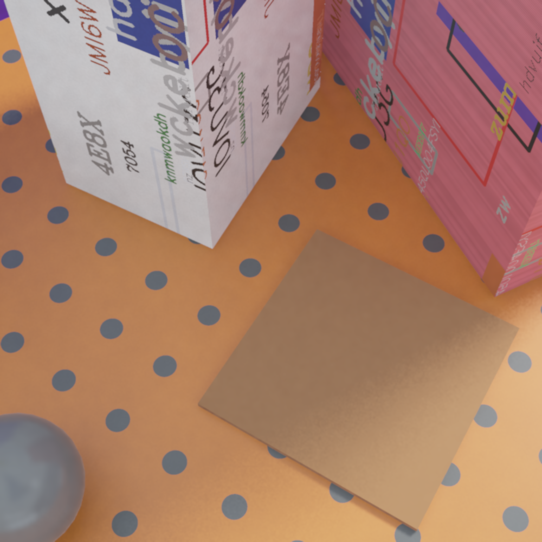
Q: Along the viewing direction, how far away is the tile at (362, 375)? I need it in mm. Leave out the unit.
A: 306
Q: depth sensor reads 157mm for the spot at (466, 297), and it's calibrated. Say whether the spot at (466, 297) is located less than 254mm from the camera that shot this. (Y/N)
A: Y
